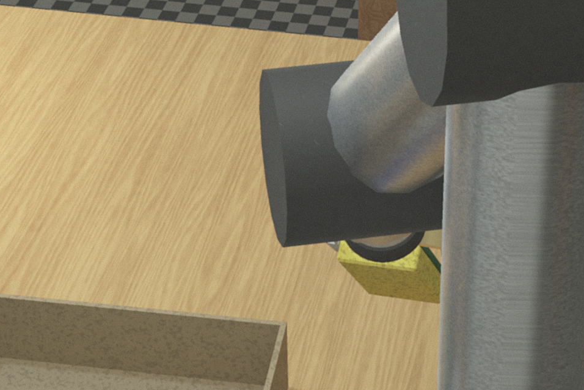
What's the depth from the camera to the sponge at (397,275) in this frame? ~115.7cm
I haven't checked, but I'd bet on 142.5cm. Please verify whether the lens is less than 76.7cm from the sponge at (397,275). no
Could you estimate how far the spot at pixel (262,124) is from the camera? ~94.6cm
